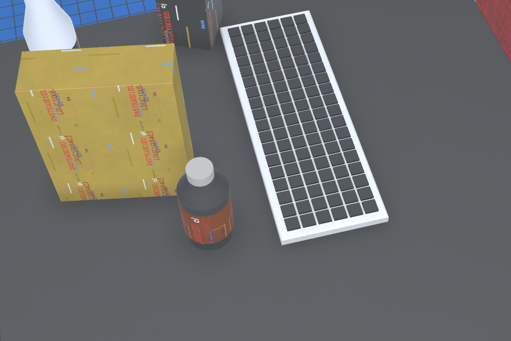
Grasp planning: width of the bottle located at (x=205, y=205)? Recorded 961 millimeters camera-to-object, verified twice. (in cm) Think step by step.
Distance from the camera ≈ 96.1 cm (as stated)
Edge pixels: (180, 208), (230, 198)
Apparent size = √((230 - 180)² + (208 - 198)²) = 51 px
Focal length ≈ 840 px
Physical size = distance from the camera · apparent size / focal length = 96.1 · 51 / 840 = 5.8 cm
